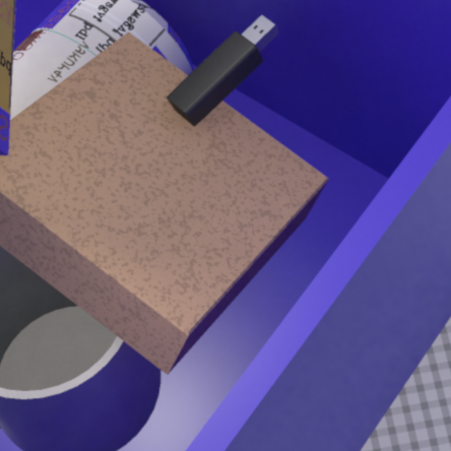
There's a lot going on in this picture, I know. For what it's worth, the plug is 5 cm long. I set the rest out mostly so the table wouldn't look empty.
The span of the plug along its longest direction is 5 cm.
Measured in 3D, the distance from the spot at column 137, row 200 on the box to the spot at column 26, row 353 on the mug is 12 cm.
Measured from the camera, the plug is 42 cm away.
